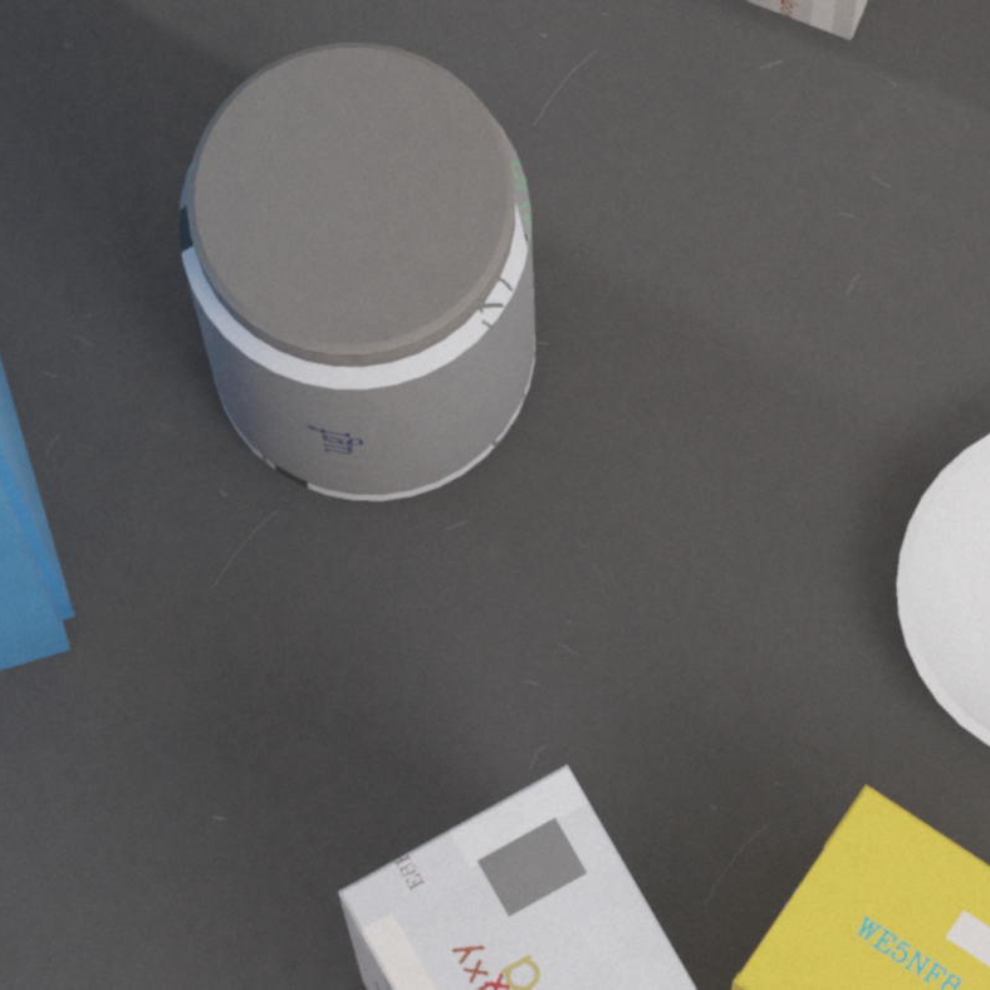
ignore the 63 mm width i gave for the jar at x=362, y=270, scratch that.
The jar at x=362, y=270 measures 84 mm across.
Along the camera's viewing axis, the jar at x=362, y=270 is 1188 mm out.
